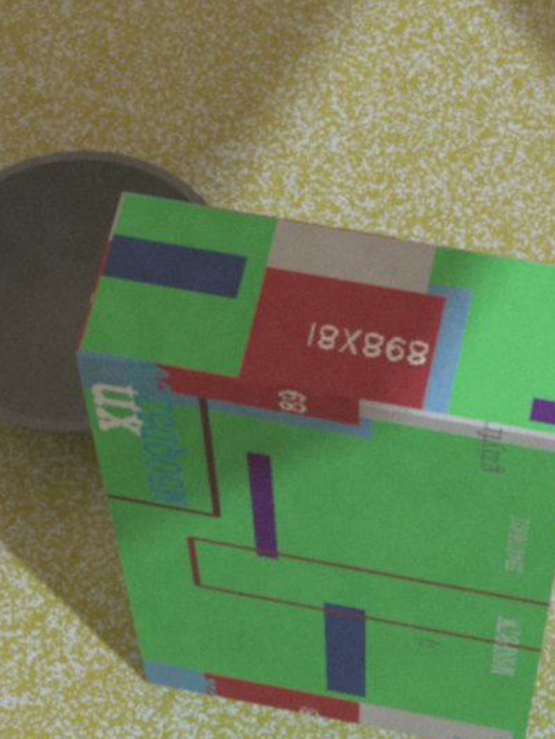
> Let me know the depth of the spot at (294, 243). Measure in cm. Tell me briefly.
Along the camera's viewing axis, the spot at (294, 243) is 48.2 cm out.
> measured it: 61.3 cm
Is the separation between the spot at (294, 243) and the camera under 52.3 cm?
no
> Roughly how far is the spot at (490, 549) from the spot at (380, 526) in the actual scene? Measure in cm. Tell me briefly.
Measured in 3D, the distance from the spot at (490, 549) to the spot at (380, 526) is 3 cm.
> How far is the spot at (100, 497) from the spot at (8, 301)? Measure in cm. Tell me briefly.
The 3D distance between the spot at (100, 497) and the spot at (8, 301) comes to 8.3 cm.
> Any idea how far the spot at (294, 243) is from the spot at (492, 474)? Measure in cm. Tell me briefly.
Straight-line distance, the spot at (294, 243) to the spot at (492, 474): 7.7 cm.
